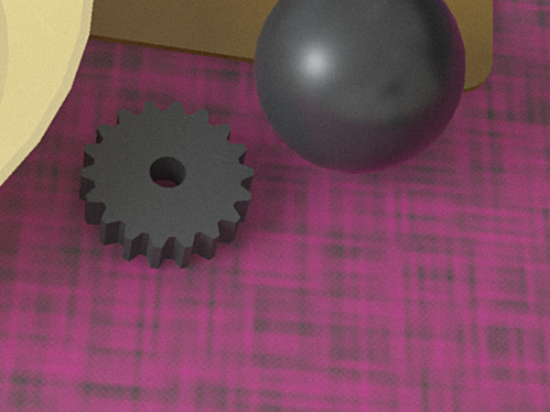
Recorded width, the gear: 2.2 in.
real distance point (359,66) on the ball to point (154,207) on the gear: 3.1 in.
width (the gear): 2.2 in.
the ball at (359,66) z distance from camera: 16.4 in.
